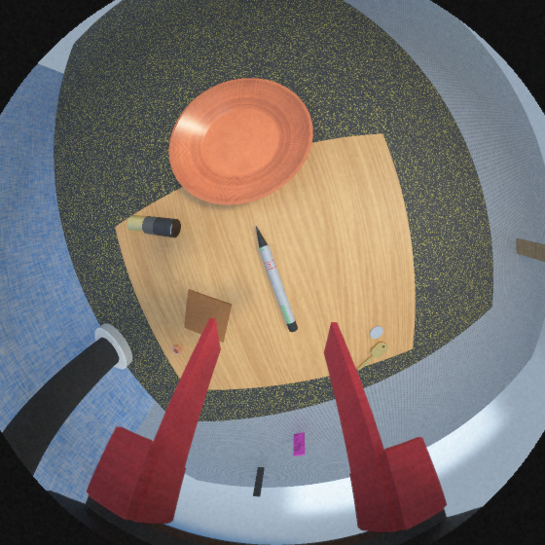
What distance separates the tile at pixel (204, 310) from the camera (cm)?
22.2 centimeters.
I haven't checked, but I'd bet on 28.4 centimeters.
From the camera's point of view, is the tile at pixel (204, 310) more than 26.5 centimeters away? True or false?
False.
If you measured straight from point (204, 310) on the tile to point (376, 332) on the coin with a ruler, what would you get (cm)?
21.1 centimeters.
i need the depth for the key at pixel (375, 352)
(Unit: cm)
21.6 centimeters.
